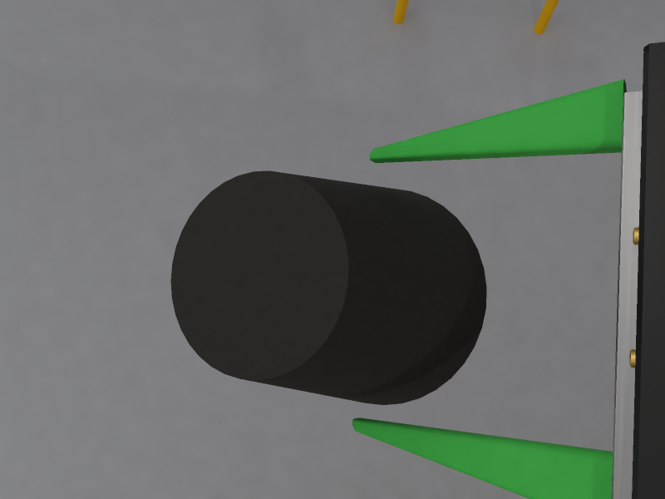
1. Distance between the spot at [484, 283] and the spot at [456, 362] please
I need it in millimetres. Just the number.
32
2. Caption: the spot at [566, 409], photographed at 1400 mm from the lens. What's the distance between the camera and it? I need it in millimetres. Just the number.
1400
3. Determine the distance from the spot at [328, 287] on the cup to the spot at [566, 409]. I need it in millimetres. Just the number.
1314
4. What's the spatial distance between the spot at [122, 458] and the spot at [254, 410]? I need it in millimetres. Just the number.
242
